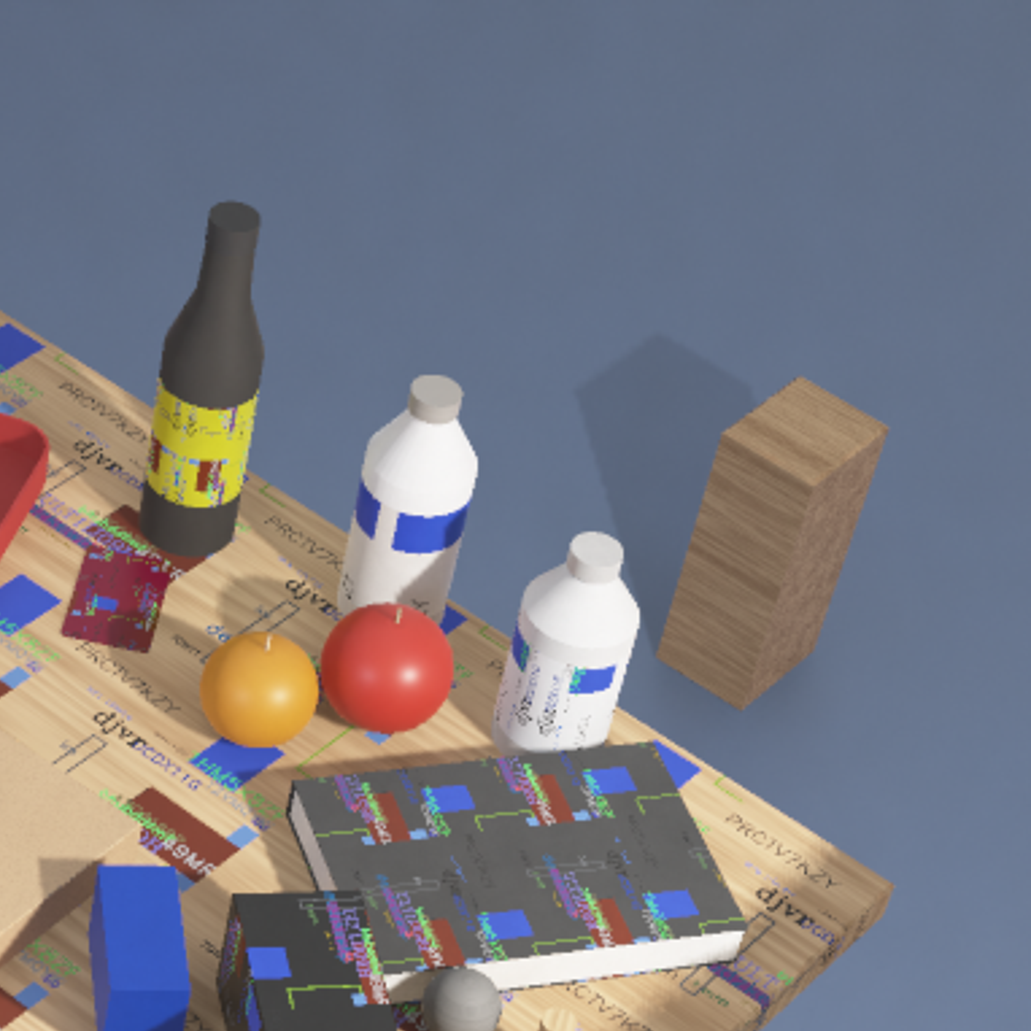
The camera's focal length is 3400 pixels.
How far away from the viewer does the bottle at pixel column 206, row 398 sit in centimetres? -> 200 cm
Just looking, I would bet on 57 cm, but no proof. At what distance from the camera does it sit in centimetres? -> 200 cm
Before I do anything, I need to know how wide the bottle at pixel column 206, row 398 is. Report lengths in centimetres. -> 6 cm
